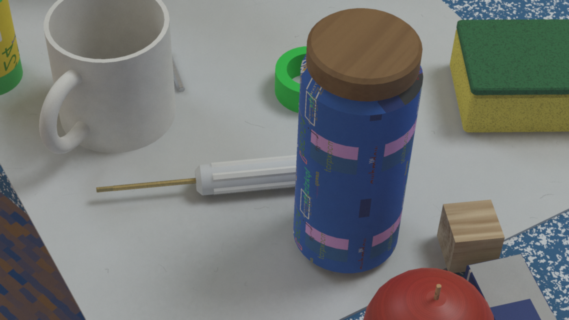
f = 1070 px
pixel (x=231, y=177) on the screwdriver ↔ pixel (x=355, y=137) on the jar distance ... 13 cm
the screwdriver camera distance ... 64 cm
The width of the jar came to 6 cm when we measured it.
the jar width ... 6 cm
